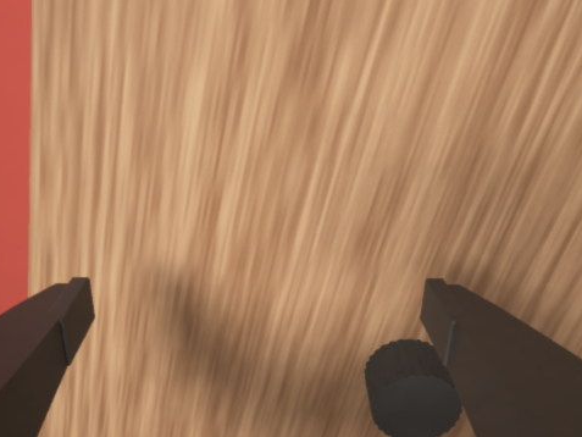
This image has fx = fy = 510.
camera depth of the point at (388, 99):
16.1 centimeters
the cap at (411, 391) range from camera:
18.4 centimeters
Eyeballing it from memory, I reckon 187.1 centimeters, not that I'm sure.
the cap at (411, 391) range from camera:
18.4 centimeters
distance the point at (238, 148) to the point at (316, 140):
2.6 centimeters
